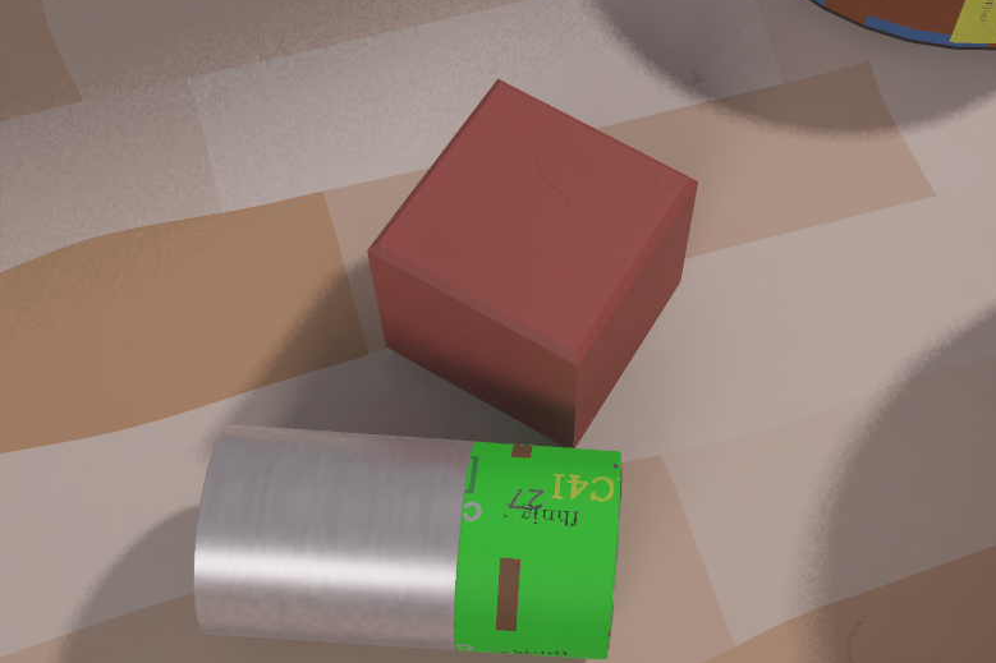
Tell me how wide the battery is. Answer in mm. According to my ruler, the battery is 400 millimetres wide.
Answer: About 25 millimetres, going by the photo. Is 400 millimetres a typo?
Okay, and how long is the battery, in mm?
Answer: 50 millimetres.
